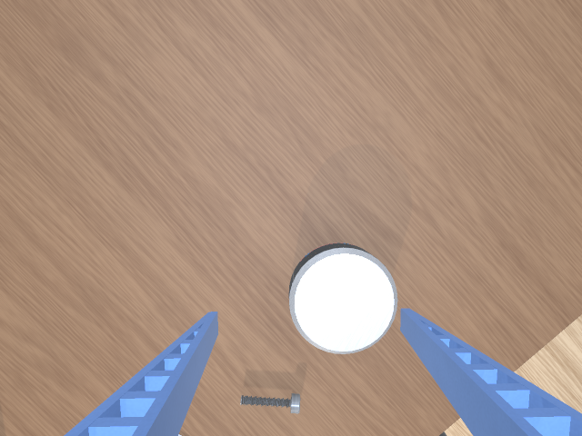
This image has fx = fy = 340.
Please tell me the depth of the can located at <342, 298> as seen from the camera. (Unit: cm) 26.2cm
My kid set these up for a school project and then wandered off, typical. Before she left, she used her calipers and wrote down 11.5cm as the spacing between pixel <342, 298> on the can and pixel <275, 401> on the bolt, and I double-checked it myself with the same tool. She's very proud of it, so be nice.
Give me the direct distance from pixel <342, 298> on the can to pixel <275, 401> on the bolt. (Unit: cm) 11.5cm
